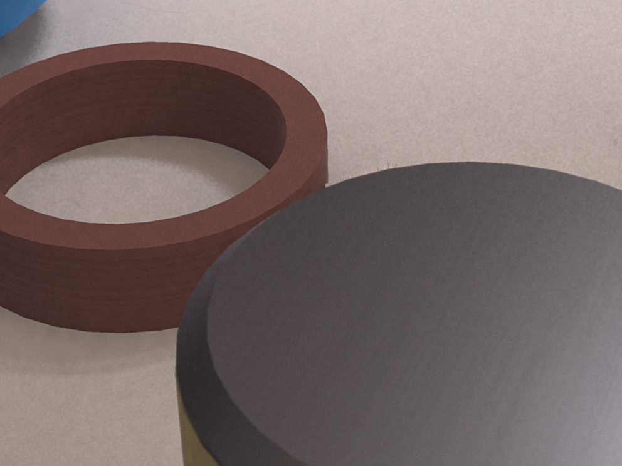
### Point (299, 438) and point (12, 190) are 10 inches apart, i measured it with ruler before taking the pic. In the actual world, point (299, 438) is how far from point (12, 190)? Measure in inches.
10

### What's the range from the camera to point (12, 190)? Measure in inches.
16

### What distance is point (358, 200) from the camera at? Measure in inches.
8

